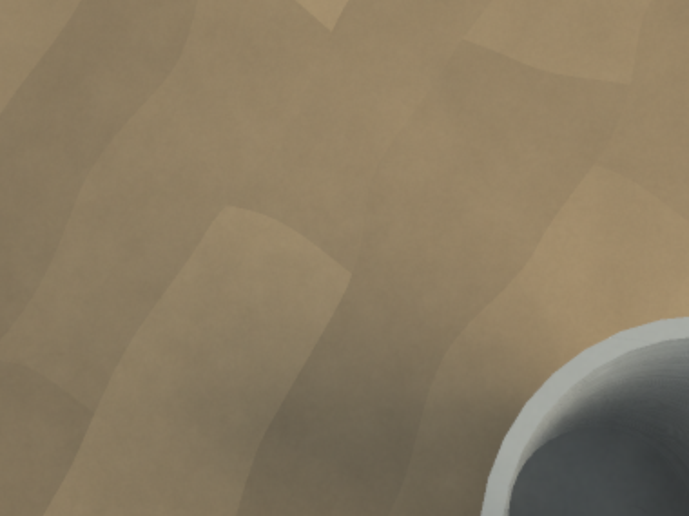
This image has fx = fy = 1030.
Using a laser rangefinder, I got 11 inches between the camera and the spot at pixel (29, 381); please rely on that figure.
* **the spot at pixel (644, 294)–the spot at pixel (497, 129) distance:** 2 inches
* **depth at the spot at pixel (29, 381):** 11 inches
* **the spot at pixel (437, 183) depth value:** 11 inches
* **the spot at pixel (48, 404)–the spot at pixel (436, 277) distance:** 4 inches
